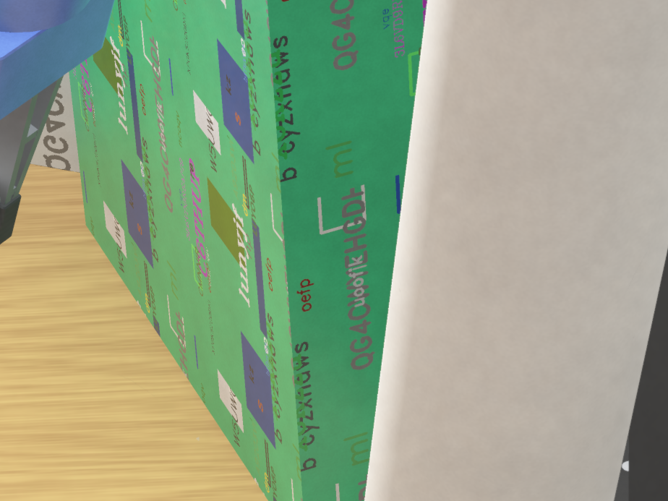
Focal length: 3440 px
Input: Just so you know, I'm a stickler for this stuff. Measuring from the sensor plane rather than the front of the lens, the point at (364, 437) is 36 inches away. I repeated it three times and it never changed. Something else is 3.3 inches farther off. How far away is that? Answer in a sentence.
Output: It works out to 39.3 inches.
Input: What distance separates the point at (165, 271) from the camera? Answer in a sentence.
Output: The camera is 38.9 inches from the point at (165, 271).
